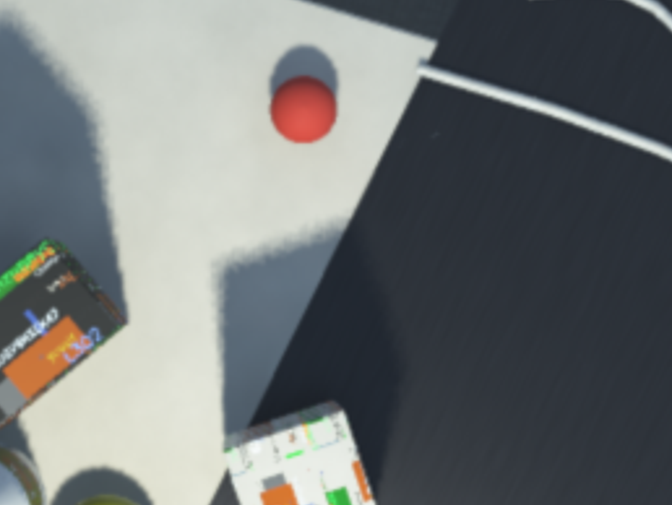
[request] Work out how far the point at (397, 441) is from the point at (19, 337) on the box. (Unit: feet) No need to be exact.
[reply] Roughly 1 foot
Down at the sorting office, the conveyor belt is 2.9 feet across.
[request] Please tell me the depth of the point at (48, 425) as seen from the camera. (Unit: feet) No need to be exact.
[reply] Roughly 6 feet
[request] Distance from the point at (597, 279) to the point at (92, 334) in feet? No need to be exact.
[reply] Roughly 1 foot
